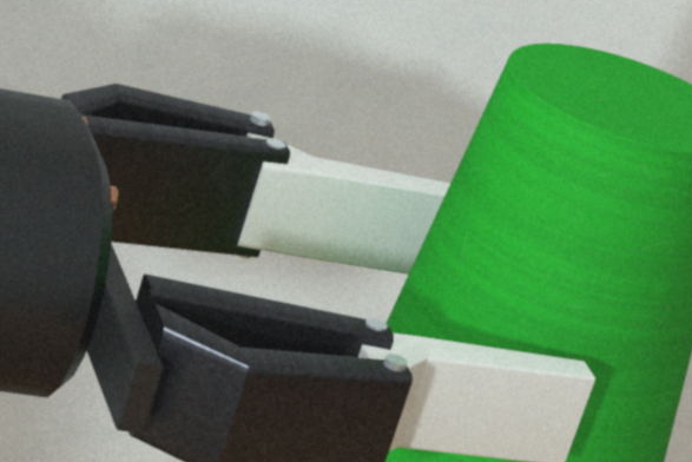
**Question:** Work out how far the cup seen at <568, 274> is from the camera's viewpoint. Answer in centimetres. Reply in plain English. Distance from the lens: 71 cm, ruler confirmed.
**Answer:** No need to estimate: it's 71 cm.

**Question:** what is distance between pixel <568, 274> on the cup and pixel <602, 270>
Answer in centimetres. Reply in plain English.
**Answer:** Straight line: 0.8 cm.

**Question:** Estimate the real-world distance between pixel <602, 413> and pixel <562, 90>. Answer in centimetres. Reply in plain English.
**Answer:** I get 7.7 cm.

